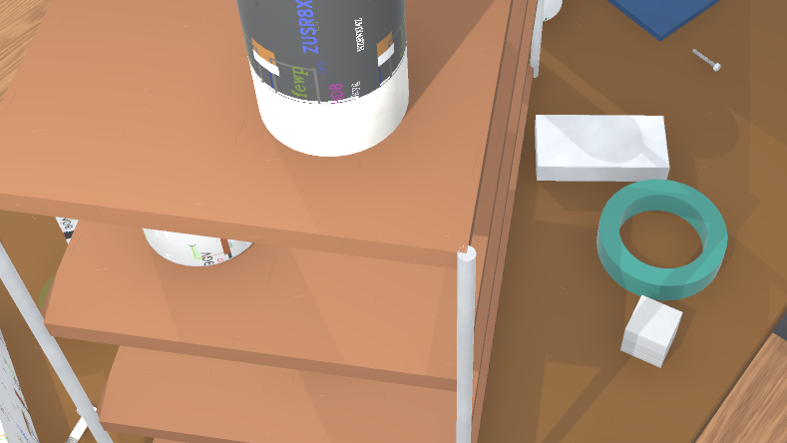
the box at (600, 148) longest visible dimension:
11.8 cm
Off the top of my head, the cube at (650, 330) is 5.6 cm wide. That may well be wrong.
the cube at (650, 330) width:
3.8 cm
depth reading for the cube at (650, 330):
94.5 cm
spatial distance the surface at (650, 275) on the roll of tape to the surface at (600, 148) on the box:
13.9 cm
